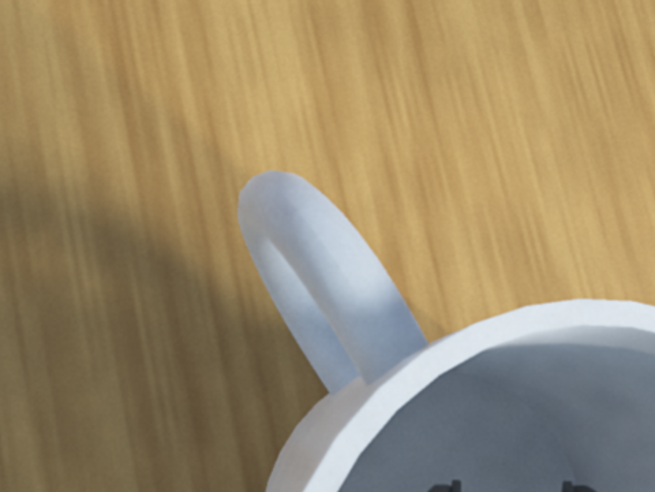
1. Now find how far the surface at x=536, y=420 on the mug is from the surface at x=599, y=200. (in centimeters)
5.9 cm
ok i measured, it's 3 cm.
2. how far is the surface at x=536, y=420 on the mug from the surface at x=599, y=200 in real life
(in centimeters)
3 cm
